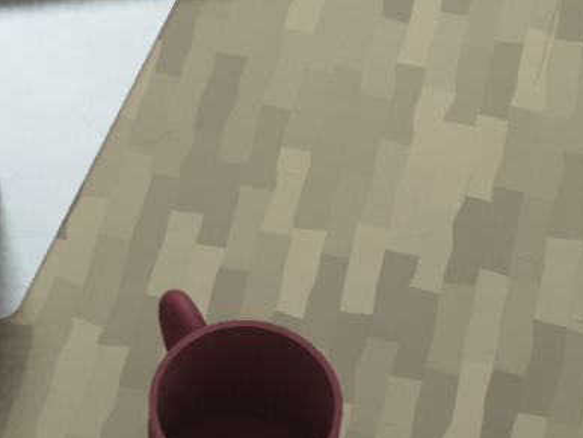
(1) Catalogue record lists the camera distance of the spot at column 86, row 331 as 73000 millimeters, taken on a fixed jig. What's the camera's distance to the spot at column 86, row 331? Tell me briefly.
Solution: 73000 millimeters can't be right. It looks like about 980 millimeters.
